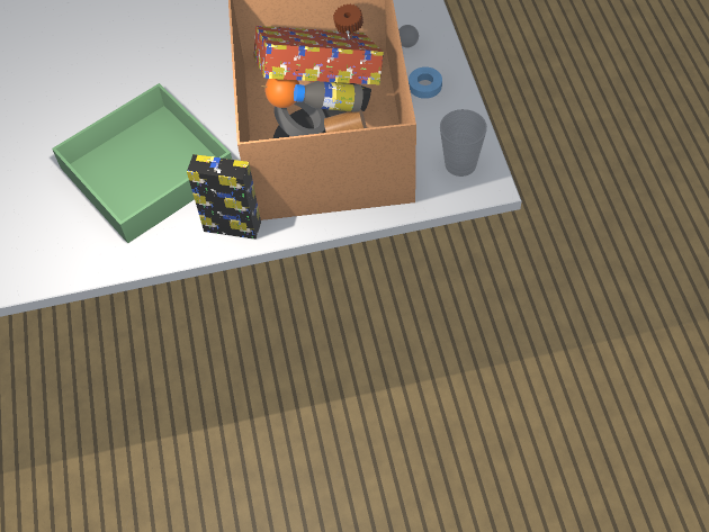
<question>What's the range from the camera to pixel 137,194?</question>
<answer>approx. 6.4 feet</answer>
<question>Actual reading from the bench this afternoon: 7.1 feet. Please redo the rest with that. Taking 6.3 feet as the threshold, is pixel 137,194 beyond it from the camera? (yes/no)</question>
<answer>yes</answer>
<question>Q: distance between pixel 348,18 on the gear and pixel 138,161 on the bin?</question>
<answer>approx. 1.8 feet</answer>
